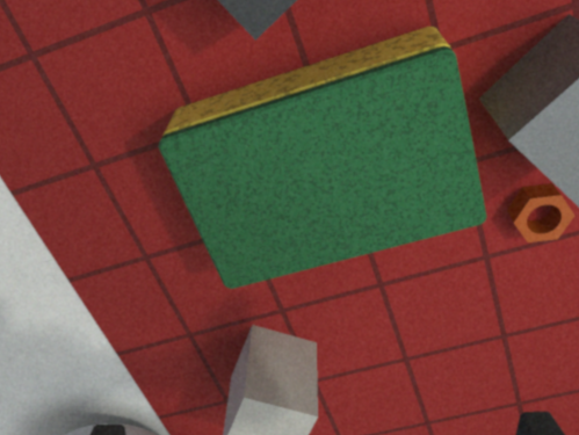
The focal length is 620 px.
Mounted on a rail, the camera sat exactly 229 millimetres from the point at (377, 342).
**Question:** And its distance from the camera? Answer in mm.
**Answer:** 229 mm.

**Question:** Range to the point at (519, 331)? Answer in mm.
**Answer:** Approximately 225 mm.

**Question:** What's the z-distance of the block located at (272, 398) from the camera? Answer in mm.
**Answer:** Approximately 199 mm.

